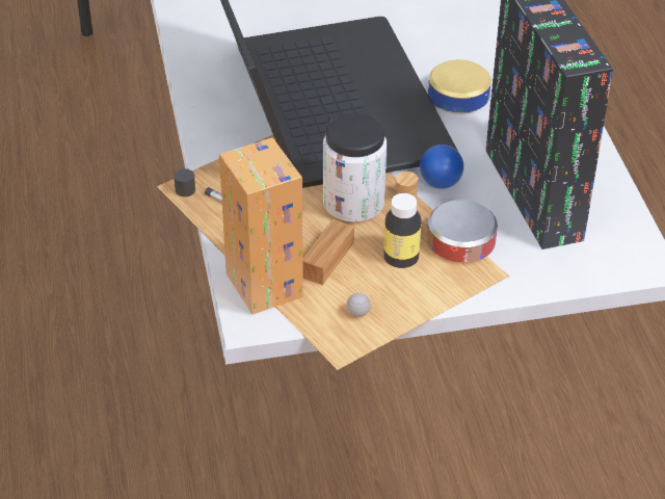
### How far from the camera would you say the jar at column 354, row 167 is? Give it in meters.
1.82

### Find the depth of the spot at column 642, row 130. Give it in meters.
3.48

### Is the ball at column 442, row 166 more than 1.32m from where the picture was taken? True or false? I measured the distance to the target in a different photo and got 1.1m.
true

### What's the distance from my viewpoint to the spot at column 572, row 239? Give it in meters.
1.86

